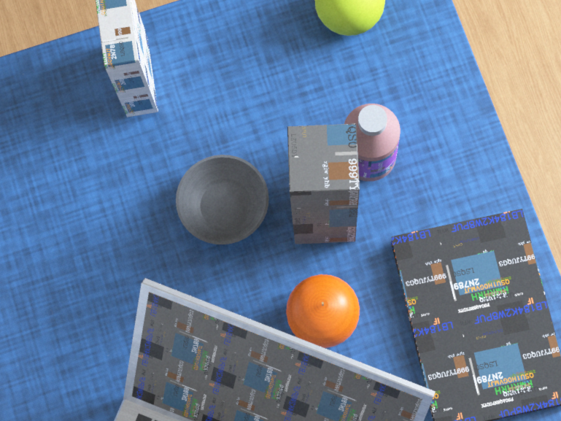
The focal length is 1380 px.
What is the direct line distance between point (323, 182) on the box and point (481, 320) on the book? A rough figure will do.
0.3 meters

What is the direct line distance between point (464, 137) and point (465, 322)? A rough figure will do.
0.2 meters

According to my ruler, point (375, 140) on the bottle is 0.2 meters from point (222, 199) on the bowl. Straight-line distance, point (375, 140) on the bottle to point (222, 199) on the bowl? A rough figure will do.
0.2 meters

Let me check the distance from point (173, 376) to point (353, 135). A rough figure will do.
0.3 meters

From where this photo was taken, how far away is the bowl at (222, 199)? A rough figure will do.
1.5 meters

